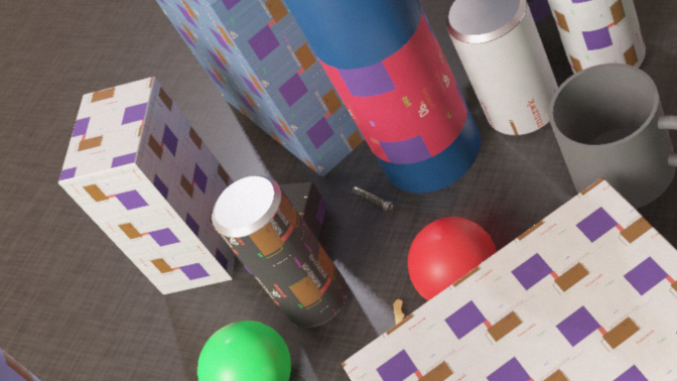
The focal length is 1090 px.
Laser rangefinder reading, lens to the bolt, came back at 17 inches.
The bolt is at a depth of 17 inches.
